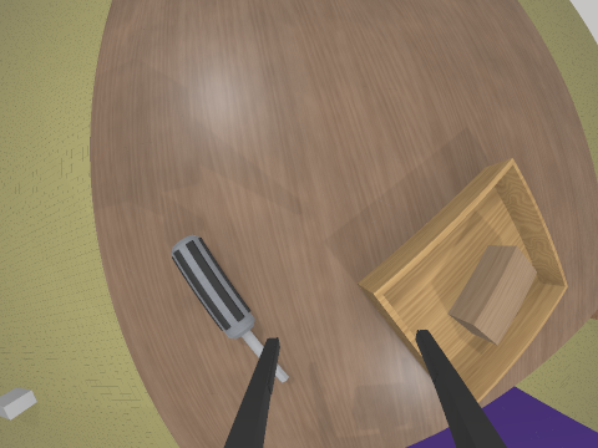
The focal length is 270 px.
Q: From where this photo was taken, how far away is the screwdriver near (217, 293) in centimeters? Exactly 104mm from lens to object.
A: 10.4 centimeters
